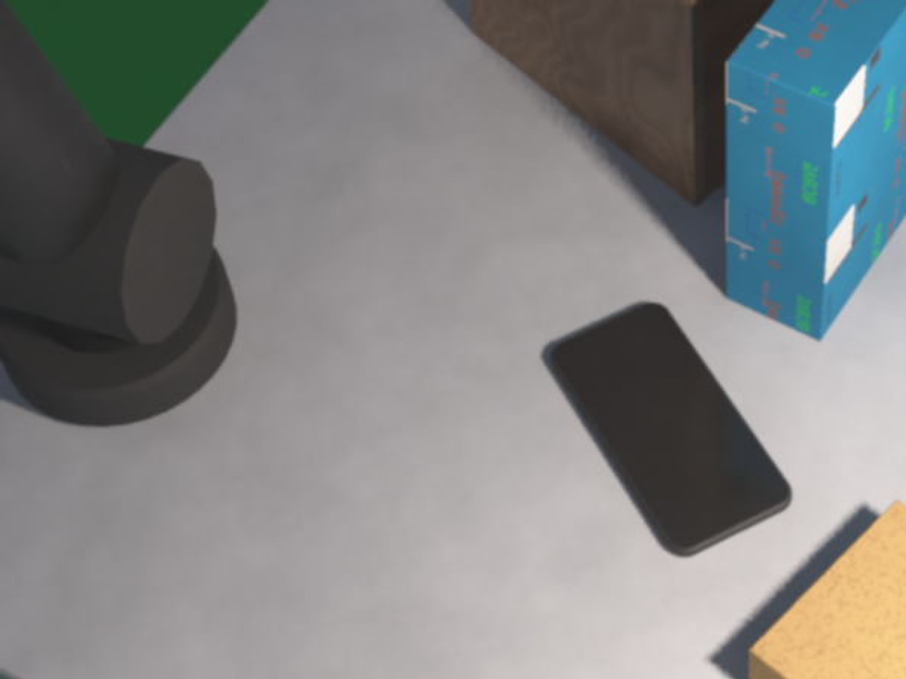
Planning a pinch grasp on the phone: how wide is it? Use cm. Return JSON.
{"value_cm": 7.4}

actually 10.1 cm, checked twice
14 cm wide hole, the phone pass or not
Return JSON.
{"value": true}

